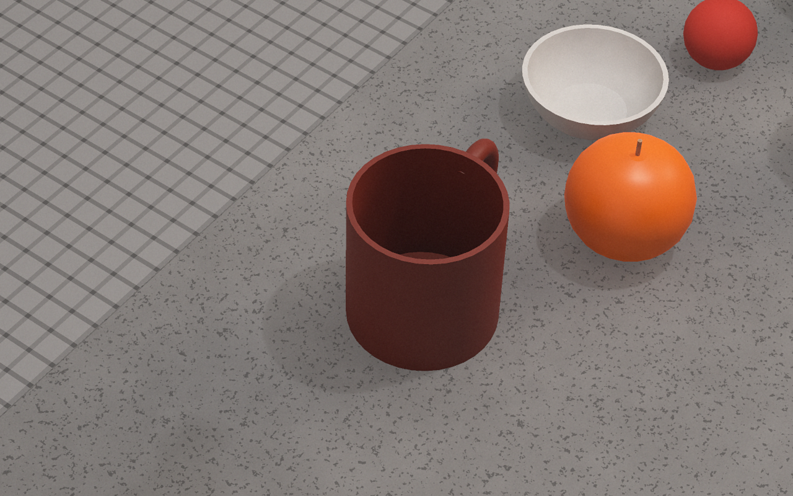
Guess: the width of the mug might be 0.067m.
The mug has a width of 0.077m.
